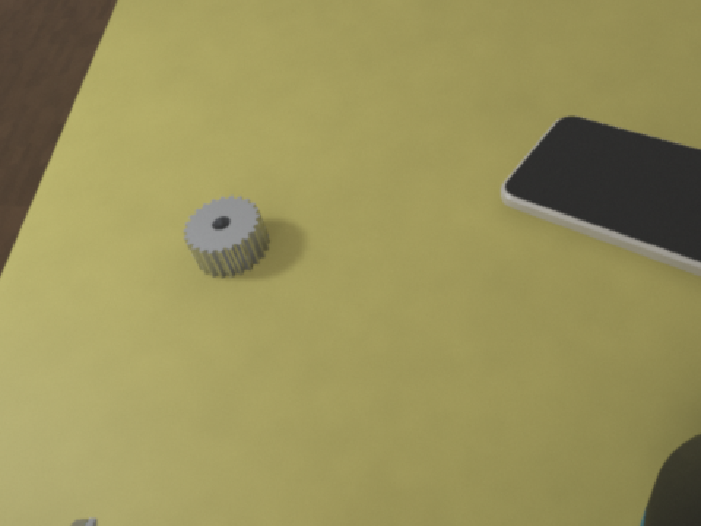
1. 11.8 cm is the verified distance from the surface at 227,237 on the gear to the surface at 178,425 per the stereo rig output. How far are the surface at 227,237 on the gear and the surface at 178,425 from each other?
It's 11.8 cm.
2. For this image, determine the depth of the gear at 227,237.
It's 42.2 cm away.
